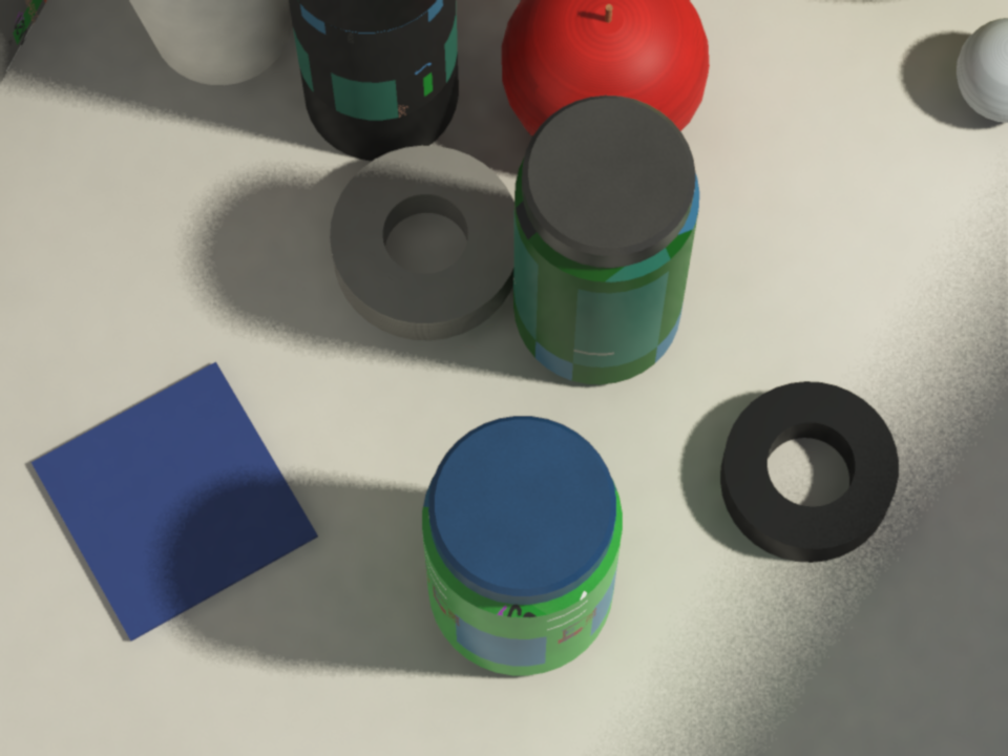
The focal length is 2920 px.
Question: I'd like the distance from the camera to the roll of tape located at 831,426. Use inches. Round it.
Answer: 42 inches

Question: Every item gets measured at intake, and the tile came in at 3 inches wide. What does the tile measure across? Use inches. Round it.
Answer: 3 inches

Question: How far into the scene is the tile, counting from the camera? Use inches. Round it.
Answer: 42 inches

